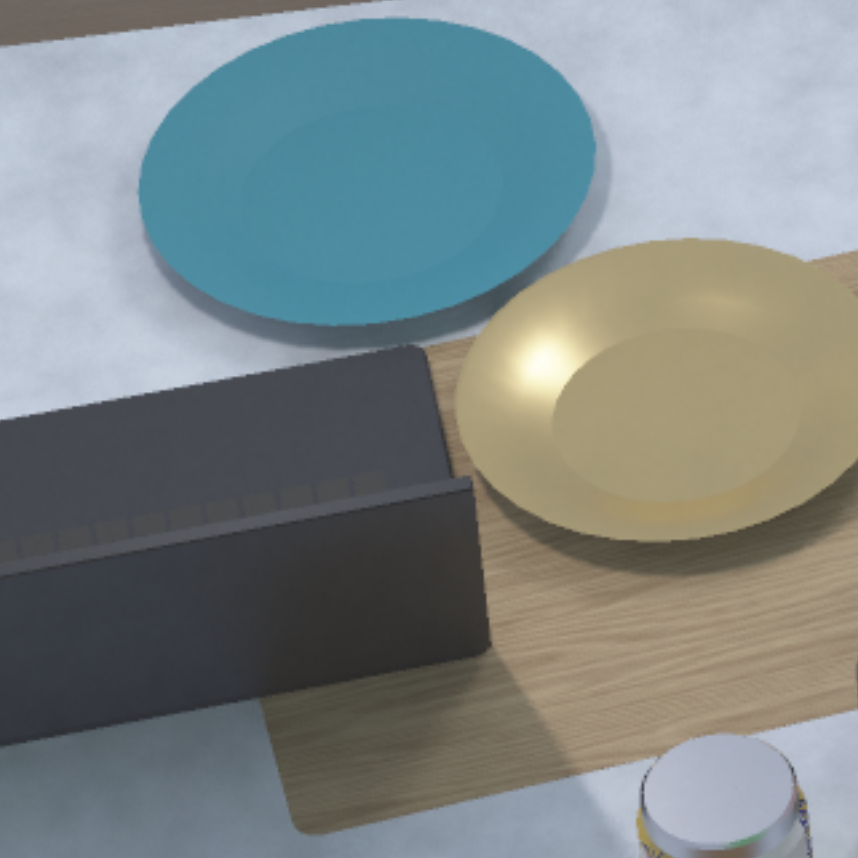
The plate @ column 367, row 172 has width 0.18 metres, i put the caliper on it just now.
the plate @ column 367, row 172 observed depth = 2.76 metres
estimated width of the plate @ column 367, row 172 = 0.18 metres
